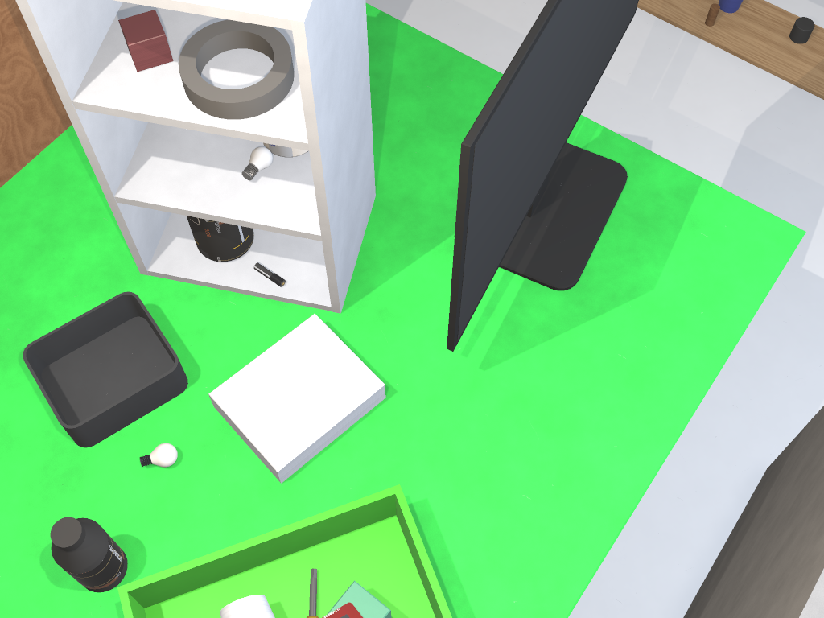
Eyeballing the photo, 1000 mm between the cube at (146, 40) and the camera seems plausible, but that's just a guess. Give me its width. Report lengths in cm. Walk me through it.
Distance: about 95.2 cm
Edges: (128, 46), (165, 33)
Size in the image = sqrt((165 - 128)^2 + (46 - 33)^2) = 39 px
Focal length: about 980 px
Real size = distance * size in the image / focal length = 95.2 * 39 / 980 = 3.8 cm
